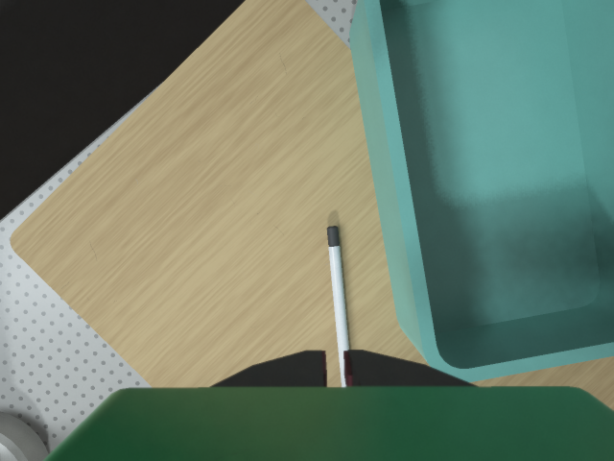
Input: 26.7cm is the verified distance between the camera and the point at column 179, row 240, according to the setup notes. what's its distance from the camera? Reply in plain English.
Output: According to the information above, 26.7cm.
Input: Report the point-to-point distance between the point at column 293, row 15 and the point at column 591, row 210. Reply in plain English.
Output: It comes to 23cm.
